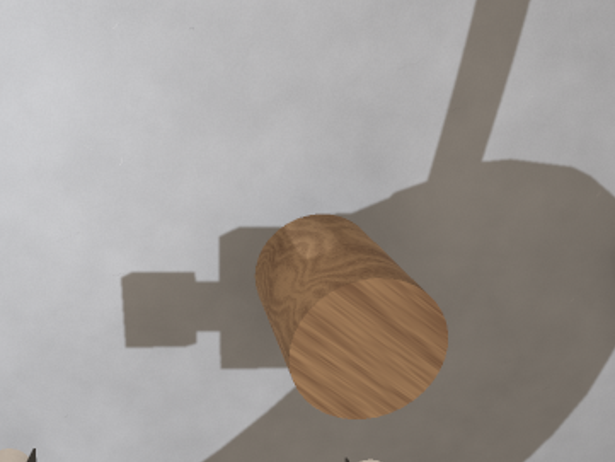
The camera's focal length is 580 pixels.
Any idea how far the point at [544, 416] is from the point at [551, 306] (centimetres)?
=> 6.8 cm.
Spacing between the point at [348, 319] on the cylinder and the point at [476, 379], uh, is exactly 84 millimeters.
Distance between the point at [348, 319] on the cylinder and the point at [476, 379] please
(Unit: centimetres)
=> 8.4 cm.
